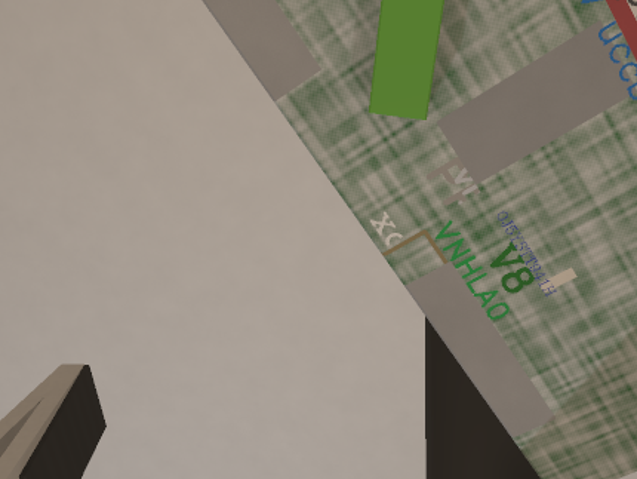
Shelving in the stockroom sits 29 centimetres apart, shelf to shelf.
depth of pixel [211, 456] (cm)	163
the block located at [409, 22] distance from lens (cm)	28.4
